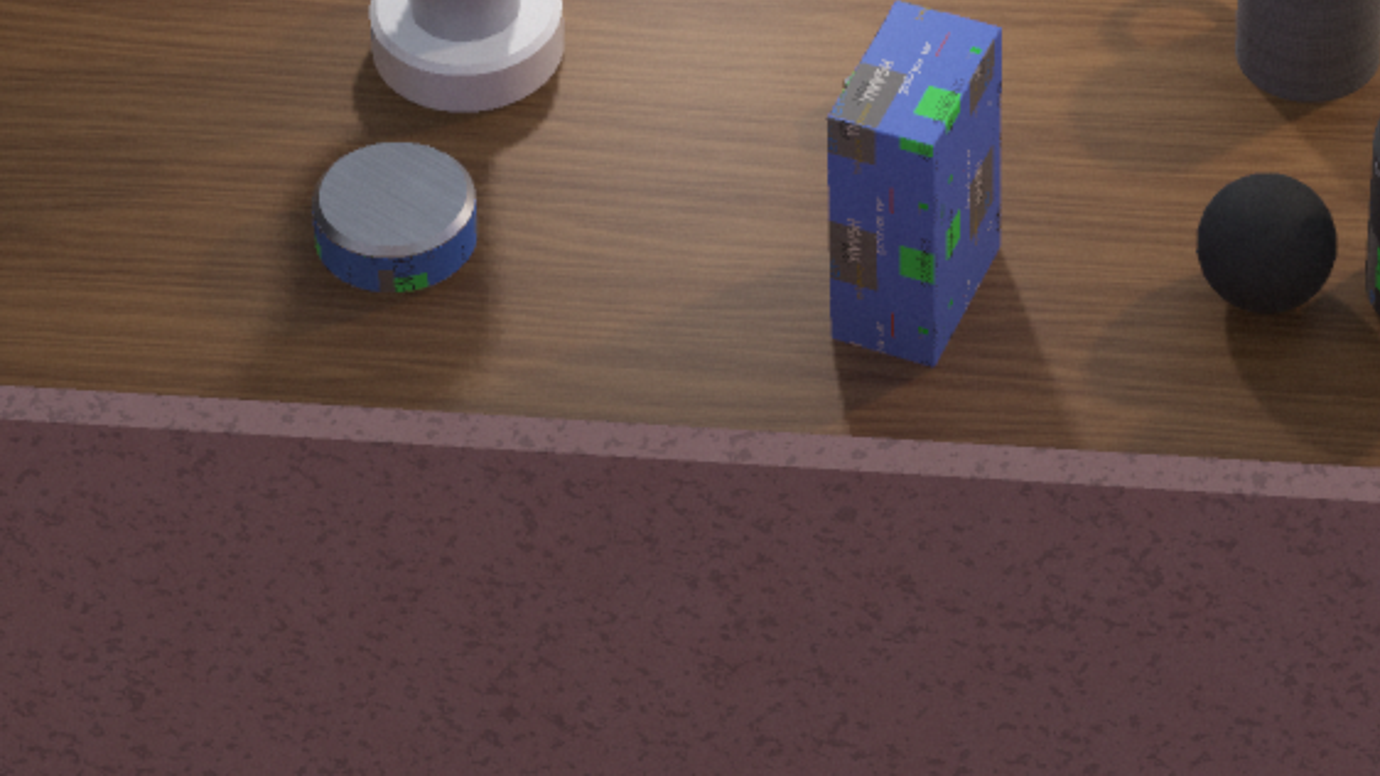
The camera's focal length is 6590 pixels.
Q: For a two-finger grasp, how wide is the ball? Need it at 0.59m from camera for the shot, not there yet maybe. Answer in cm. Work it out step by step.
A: Depth ~ 337.7 cm
Endpoints: (1217, 194), (1315, 291)
Span in the image = sqrt((1315 - 1217)**2 + (291 - 194)**2) = 138 px
Actual span = depth * span in the image / focal length = 337.7 * 138 / 6590 = 7.1 cm
